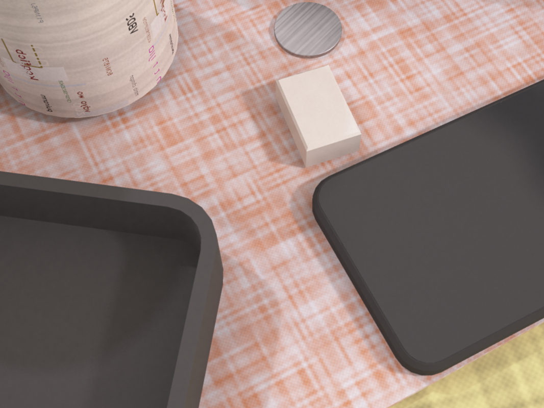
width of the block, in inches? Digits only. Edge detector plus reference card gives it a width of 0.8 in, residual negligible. 0.8
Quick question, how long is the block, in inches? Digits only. 1.2
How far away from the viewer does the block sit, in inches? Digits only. 10.2
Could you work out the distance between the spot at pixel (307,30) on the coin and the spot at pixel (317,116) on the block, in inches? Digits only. 1.7
